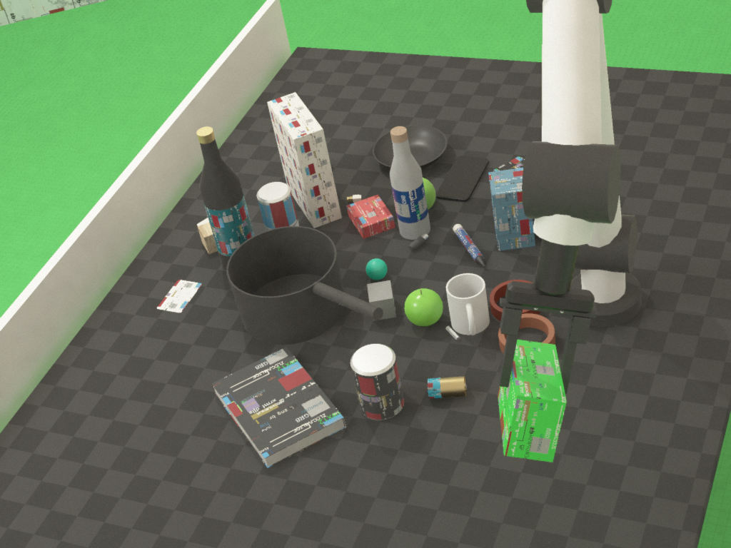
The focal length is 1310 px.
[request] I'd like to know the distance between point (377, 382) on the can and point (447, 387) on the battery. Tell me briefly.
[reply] About 0.4 feet.
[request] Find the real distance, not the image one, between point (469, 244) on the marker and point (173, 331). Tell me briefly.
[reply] I get 1.9 feet.
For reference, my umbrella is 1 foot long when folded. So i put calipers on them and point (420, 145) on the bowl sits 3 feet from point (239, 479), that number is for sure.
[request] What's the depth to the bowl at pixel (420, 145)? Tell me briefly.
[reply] The depth is 8.8 feet.
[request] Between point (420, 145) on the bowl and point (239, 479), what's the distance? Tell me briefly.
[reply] The answer is 3 feet.
